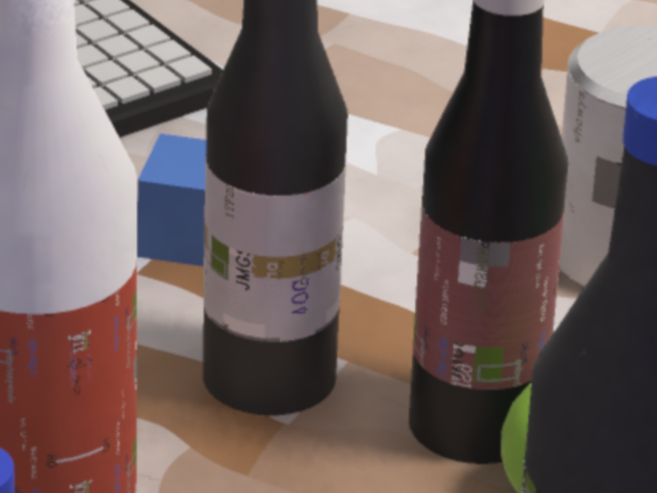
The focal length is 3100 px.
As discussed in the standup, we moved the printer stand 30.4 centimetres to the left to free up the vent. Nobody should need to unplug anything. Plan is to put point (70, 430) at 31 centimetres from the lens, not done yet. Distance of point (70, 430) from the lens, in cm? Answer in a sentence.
Point (70, 430) is at a depth of 119.6 centimetres.

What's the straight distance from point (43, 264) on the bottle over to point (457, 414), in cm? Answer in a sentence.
The Euclidean distance from point (43, 264) on the bottle to point (457, 414) measures 24.8 centimetres.

